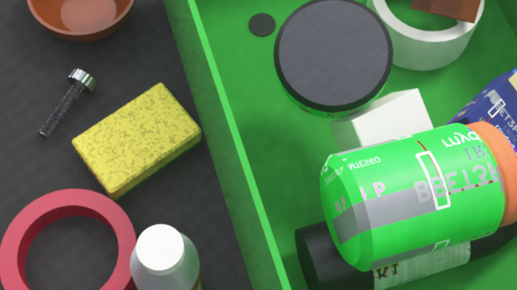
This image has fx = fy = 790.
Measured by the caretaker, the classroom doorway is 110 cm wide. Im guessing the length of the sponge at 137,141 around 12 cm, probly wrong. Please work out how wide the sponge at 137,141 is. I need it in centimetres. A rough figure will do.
6 cm
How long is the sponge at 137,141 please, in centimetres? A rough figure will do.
9 cm
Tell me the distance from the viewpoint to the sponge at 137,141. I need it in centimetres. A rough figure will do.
64 cm
